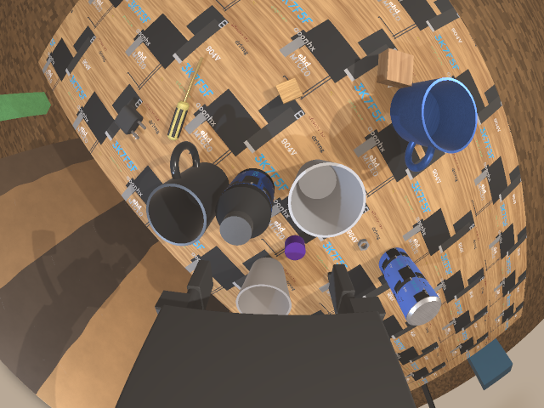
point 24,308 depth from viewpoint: 28.2 centimeters.
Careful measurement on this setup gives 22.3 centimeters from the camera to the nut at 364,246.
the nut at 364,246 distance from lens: 22.3 centimeters.
